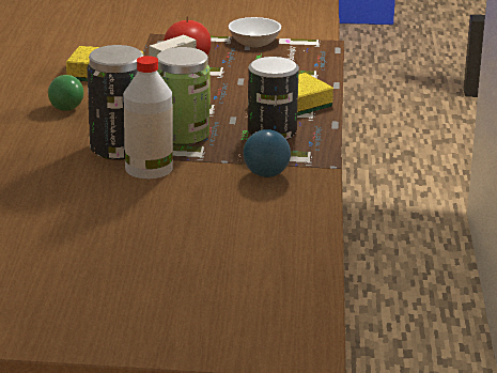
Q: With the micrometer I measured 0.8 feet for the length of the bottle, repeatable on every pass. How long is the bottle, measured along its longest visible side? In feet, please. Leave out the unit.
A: 0.8
